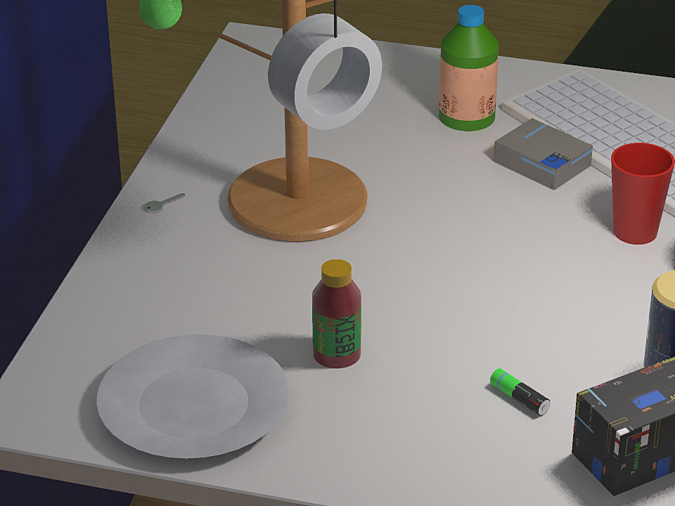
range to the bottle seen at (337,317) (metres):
1.89
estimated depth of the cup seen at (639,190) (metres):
2.05
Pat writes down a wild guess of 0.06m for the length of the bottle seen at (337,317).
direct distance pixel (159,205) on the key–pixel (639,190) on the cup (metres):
0.54
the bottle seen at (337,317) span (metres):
0.11
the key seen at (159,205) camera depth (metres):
2.16
